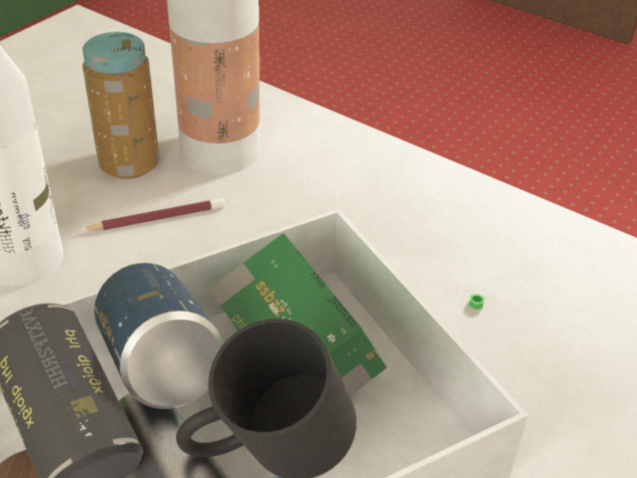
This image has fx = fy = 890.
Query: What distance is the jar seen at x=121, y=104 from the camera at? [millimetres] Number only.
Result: 870
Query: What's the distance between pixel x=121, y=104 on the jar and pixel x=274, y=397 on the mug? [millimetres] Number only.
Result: 378
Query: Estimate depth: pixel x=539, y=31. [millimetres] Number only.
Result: 2570
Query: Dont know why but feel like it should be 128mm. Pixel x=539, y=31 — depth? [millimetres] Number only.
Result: 2570
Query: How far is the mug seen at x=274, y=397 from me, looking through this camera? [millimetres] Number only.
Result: 635
